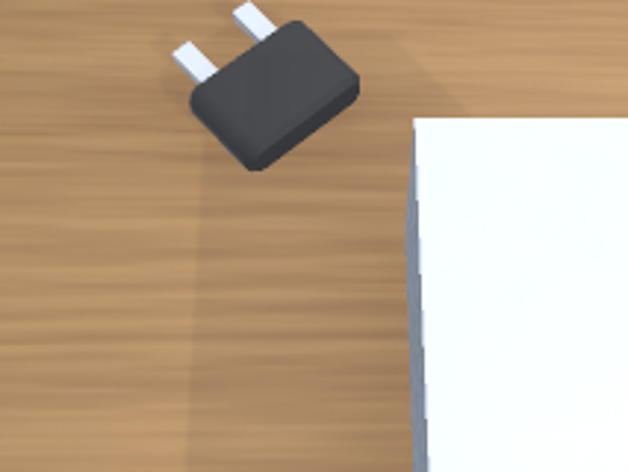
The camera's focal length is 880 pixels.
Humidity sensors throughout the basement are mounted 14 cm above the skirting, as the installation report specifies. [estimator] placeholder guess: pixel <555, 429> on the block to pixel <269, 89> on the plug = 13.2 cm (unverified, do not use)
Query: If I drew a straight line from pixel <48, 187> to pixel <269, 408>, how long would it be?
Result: 9 cm
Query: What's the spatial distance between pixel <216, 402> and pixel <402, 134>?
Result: 9.5 cm
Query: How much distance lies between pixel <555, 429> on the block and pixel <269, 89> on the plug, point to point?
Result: 13.1 cm
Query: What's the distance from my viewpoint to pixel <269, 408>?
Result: 23 cm
